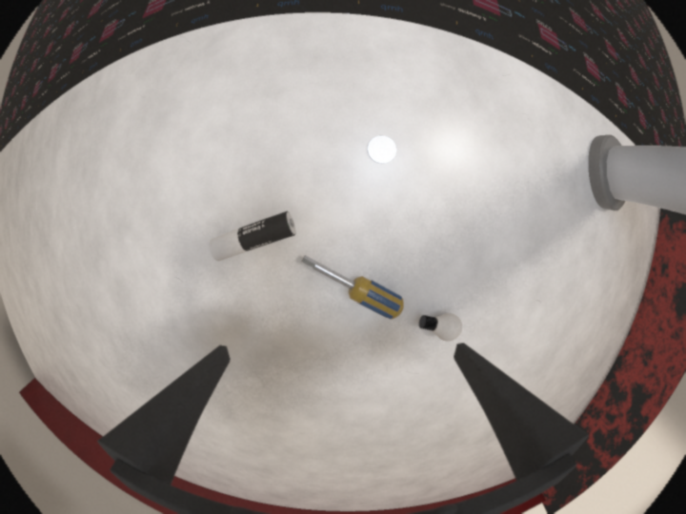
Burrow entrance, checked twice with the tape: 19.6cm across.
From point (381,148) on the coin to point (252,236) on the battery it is 10.9cm.
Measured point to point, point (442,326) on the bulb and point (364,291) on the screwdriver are 7.2cm apart.
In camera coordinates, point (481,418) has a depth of 24.7cm.
